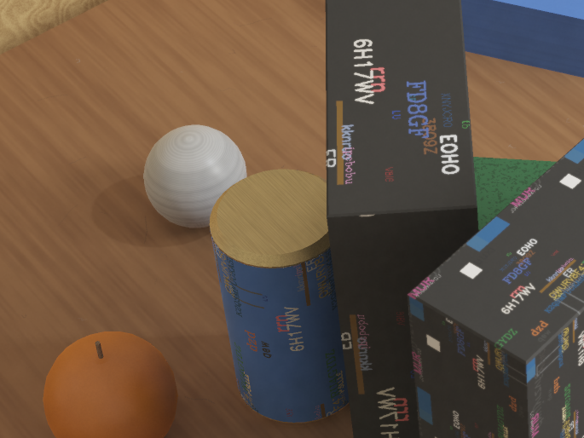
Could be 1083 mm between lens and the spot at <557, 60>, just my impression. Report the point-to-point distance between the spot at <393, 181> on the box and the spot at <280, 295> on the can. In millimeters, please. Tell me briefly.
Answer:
Estimated: 210 mm.
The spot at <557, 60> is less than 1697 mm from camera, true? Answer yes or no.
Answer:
yes
